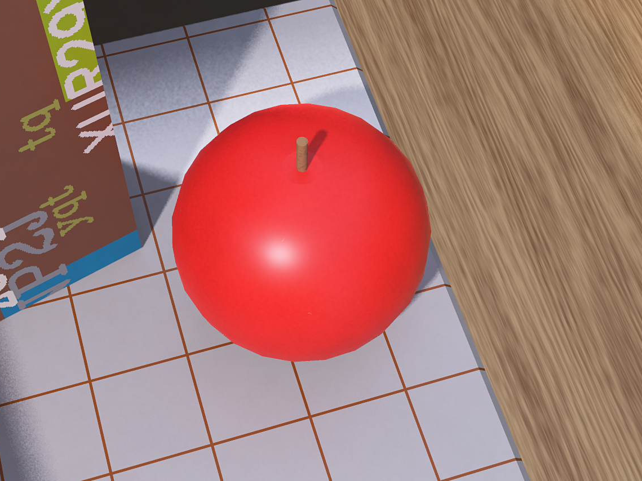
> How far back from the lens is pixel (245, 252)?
Around 0.256 metres
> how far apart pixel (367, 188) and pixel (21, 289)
Around 0.097 metres
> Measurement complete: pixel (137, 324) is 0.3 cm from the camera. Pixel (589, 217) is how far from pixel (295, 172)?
Around 1.128 metres
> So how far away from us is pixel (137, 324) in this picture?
0.3 cm can't be right. It looks like about 0.303 metres.
